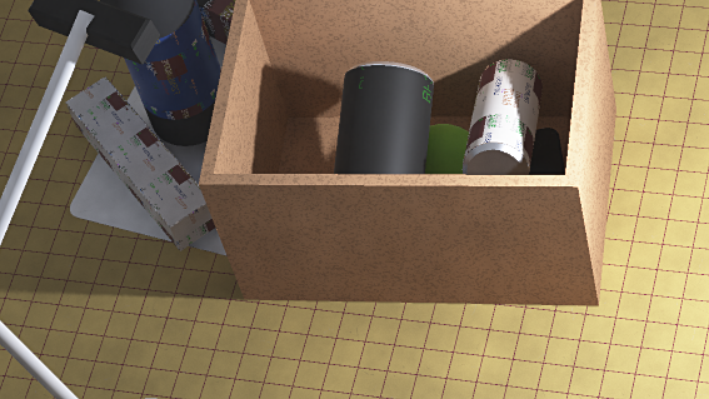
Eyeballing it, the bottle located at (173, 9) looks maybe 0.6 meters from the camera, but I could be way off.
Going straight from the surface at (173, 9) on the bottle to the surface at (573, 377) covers 0.4 meters.
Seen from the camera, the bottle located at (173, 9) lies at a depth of 2 meters.
